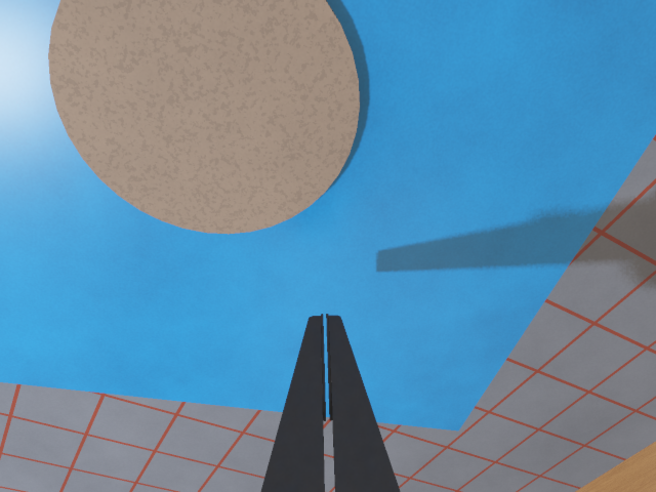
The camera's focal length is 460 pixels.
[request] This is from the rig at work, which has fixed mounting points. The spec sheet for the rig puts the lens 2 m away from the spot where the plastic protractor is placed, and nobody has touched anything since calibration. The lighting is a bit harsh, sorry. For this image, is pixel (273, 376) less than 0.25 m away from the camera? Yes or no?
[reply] yes
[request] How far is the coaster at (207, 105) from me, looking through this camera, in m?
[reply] 0.13 m
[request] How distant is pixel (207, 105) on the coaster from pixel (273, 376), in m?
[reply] 0.124 m
